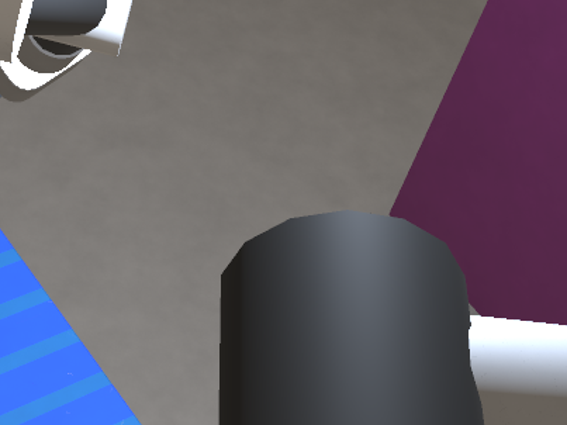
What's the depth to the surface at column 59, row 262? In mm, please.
2211

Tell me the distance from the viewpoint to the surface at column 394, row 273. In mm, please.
582

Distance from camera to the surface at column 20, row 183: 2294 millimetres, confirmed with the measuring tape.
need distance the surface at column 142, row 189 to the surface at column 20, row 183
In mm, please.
193

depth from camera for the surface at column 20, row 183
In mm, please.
2294

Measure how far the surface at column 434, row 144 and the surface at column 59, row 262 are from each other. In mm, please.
593

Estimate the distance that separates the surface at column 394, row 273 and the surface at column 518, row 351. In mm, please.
67

